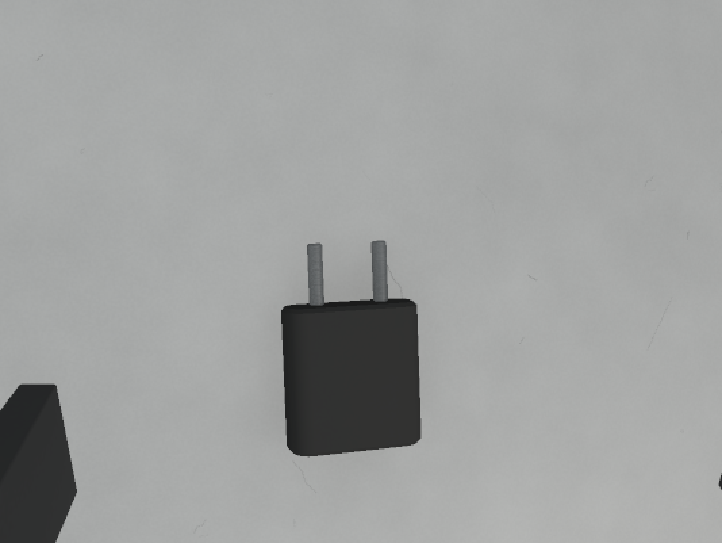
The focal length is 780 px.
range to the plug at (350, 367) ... 21.7 cm
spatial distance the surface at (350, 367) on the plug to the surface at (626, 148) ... 11.8 cm
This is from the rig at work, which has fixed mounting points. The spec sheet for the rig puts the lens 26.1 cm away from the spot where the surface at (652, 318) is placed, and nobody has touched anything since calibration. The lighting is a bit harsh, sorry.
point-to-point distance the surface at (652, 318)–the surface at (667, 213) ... 3.5 cm
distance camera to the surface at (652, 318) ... 26.1 cm
